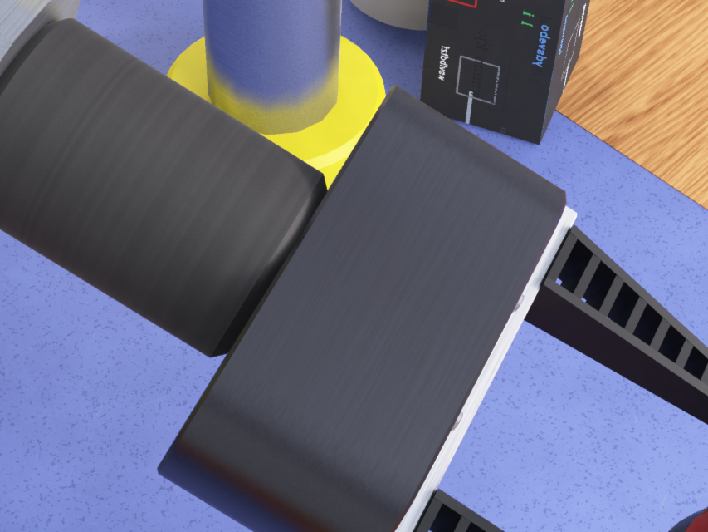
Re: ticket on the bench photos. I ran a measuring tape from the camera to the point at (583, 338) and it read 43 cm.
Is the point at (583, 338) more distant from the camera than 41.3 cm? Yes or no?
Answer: Yes.
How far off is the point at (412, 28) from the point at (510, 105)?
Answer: 10.5 cm.
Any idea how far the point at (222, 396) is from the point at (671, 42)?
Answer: 62.7 cm.
